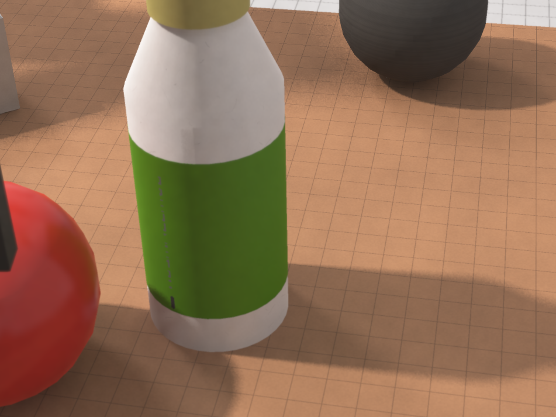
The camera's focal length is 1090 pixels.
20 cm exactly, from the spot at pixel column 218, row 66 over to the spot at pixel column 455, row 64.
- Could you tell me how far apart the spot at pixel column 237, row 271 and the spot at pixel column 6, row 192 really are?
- 8 cm
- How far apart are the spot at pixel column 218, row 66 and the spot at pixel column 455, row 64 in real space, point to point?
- 20 cm
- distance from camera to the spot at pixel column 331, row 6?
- 219 cm
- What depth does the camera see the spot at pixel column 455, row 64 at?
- 48 cm
